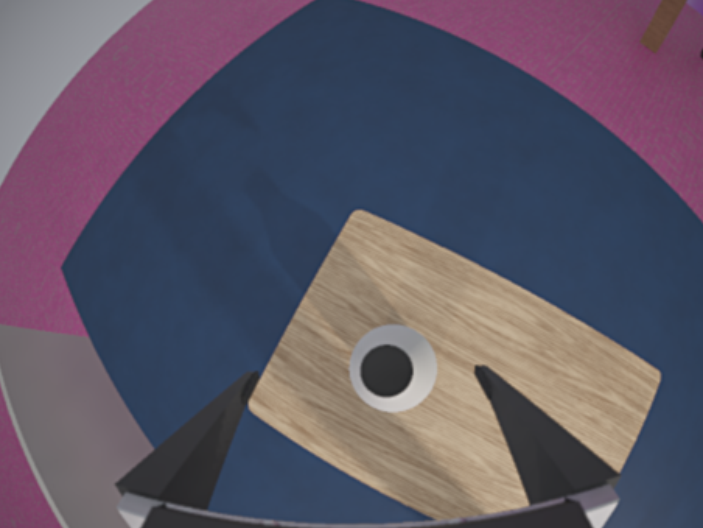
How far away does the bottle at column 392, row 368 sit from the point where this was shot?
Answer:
roughly 178 mm
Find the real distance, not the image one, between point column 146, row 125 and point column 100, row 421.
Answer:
roughly 1984 mm
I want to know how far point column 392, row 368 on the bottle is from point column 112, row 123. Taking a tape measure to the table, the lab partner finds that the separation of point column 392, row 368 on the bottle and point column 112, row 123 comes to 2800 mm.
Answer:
2800 mm
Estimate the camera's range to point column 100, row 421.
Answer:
roughly 502 mm
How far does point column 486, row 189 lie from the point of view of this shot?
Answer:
roughly 382 mm
